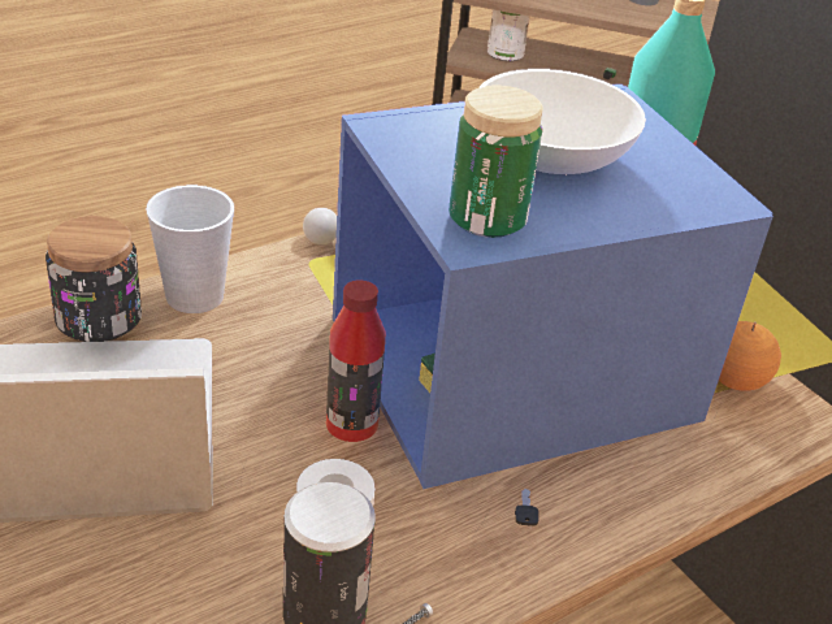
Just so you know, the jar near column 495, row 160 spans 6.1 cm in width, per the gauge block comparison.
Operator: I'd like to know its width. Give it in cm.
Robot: 6.1 centimetres.
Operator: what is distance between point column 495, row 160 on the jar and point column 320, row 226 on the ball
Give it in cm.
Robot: 43.5 centimetres.
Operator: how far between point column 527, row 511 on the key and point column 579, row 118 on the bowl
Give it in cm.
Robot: 35.2 centimetres.
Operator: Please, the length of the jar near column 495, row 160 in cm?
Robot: 11.4 centimetres.
